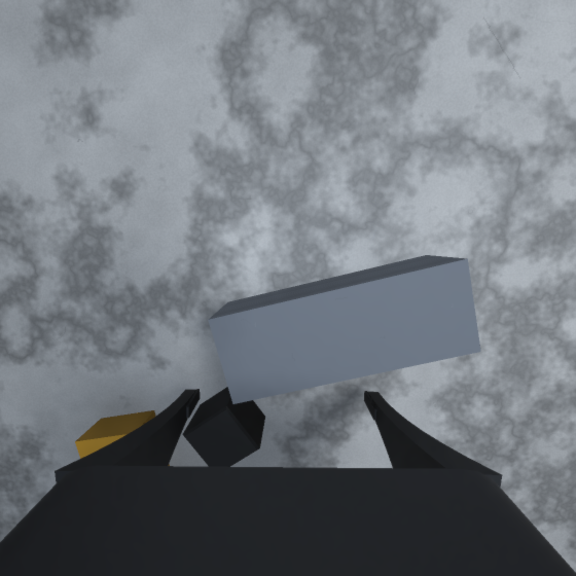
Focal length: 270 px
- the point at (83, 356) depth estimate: 5.6 in.
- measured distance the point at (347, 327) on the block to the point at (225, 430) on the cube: 2.8 in.
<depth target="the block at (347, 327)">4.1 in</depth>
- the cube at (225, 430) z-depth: 4.7 in.
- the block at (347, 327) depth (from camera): 4.1 in.
